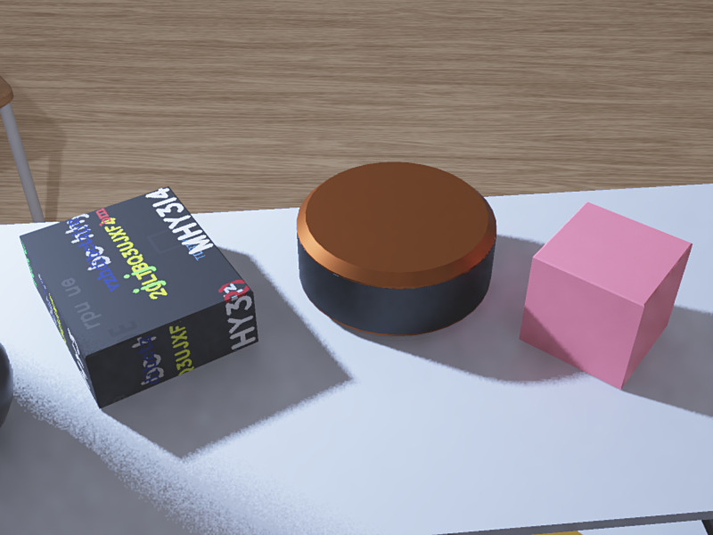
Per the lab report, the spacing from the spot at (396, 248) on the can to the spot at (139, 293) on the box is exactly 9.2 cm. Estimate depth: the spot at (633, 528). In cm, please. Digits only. 50.2
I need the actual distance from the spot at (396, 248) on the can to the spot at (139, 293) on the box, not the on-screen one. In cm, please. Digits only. 9.2
